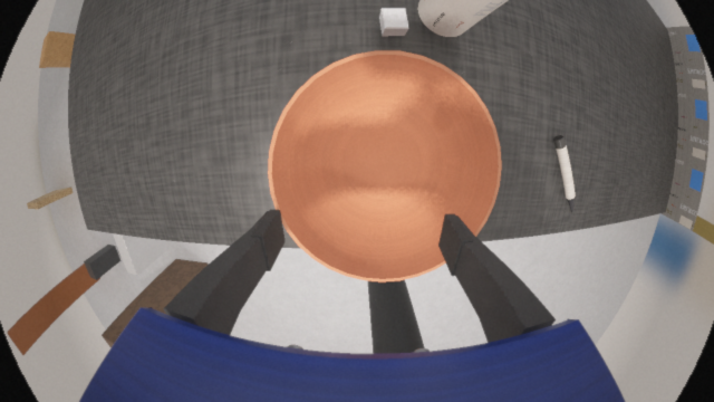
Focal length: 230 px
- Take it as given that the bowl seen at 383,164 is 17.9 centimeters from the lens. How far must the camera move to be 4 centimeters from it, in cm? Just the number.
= 13.9
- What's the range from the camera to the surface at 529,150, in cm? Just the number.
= 17.7
